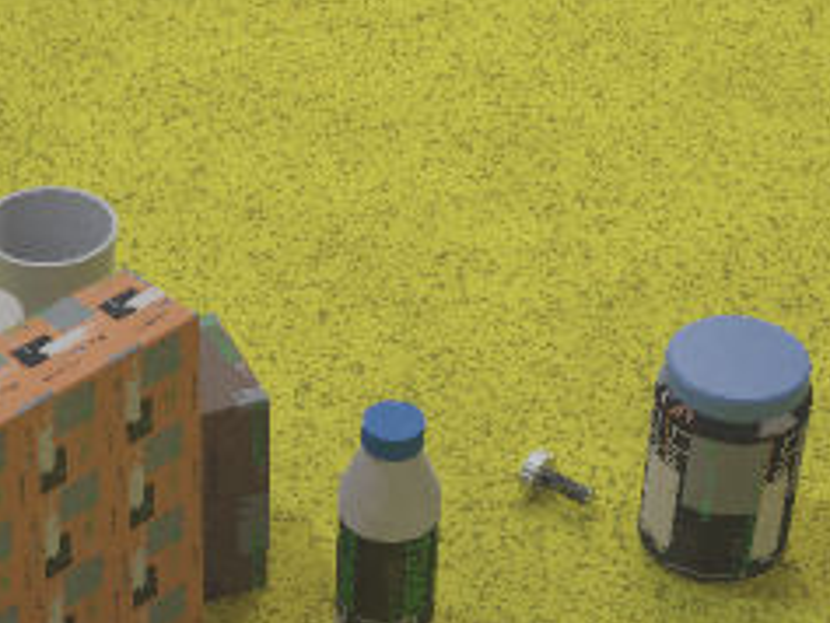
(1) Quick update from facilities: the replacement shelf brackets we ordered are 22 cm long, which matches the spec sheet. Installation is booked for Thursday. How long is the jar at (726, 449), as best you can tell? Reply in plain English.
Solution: The span of the jar at (726, 449) along its longest direction is 14 cm.
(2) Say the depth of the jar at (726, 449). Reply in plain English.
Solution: Relative to the camera, the jar at (726, 449) sits at a depth of 132 cm.
